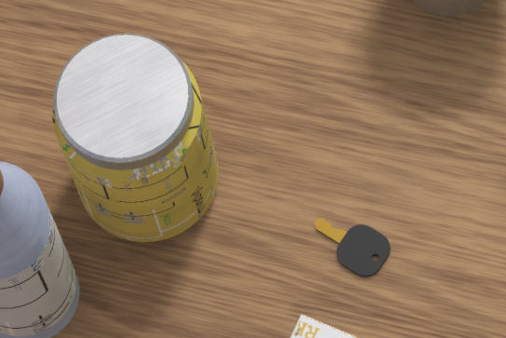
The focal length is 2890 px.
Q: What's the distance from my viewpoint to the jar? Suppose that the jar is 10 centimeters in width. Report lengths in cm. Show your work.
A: Real span = 10.0 cm, as given
Endpoints: (67, 164), (204, 110)
Span in the image = sqrt((204 - 67)^2 + (164 - 110)^2) = 147 px
Distance from the camera = focal length * real span / span in the image = 2890 * 10.0 / 147 = 196.6 cm
